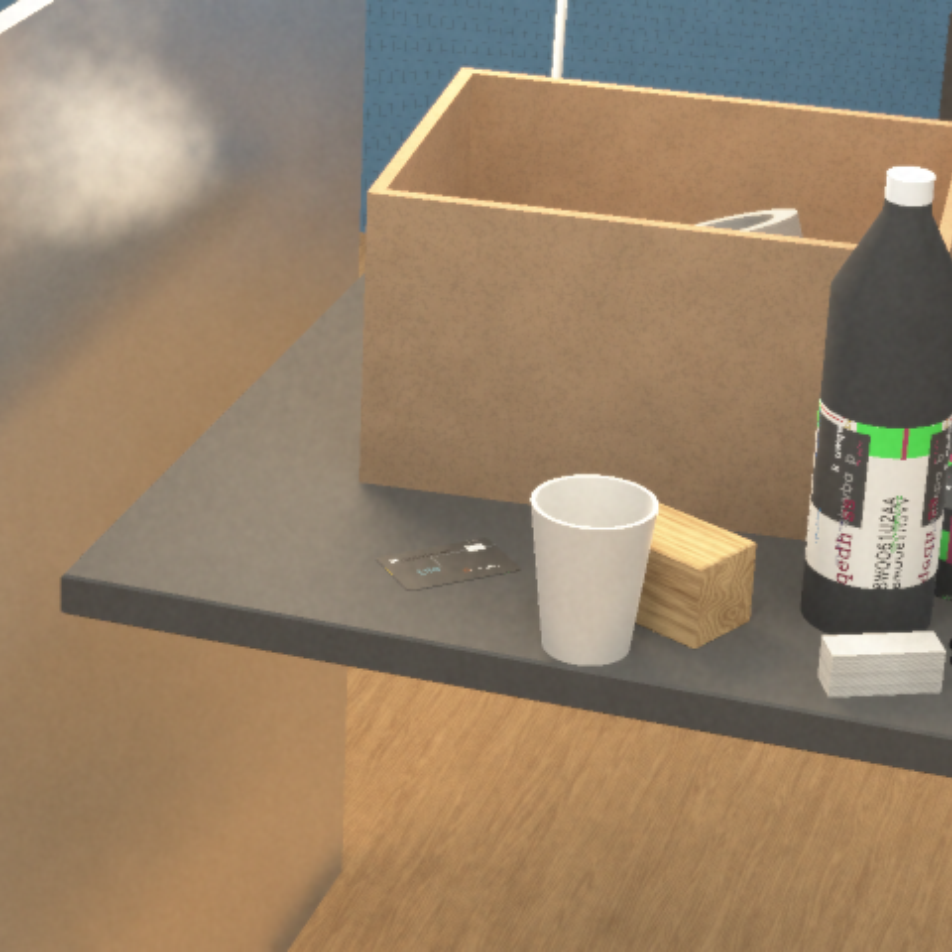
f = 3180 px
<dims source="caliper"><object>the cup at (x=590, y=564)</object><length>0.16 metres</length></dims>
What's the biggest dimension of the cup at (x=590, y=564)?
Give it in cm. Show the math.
Real size = 16.0 cm (as stated)
Answer: 16.0 cm
